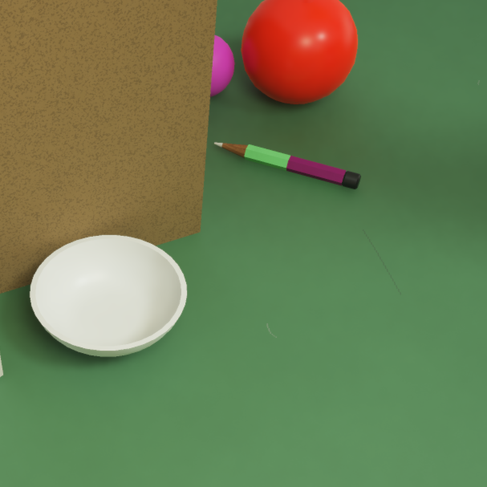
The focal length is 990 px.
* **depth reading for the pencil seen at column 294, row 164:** 63.1cm
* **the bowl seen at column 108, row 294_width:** 8.5cm
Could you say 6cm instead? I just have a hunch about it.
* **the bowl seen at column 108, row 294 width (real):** 8.5cm
